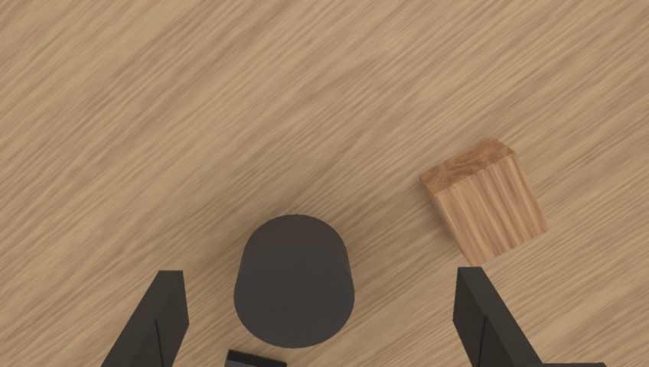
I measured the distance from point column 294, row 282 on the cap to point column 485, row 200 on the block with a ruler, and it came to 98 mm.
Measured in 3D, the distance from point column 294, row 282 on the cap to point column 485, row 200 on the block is 98 mm.
